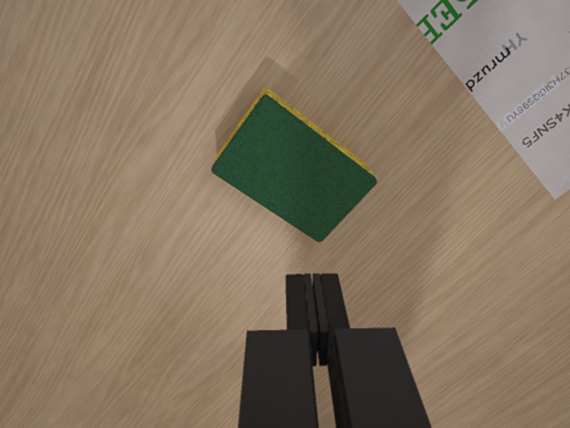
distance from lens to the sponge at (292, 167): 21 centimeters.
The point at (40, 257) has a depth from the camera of 26 centimeters.
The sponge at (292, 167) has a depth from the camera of 21 centimeters.
